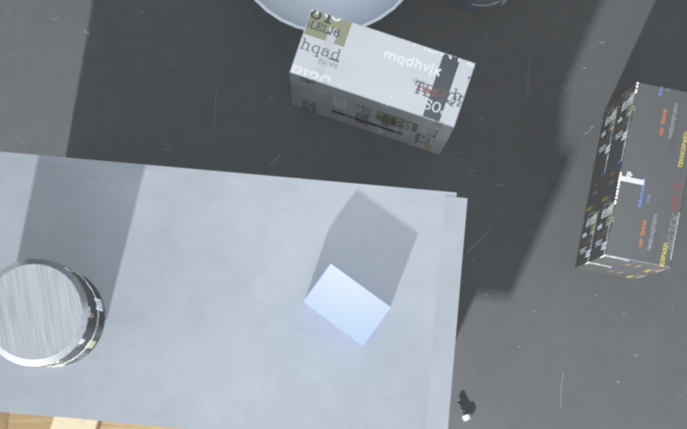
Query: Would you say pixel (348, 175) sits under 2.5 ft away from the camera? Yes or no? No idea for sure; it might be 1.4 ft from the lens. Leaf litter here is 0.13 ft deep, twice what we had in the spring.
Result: No.
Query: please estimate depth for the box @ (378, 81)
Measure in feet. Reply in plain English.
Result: About 5.5 ft from the camera.
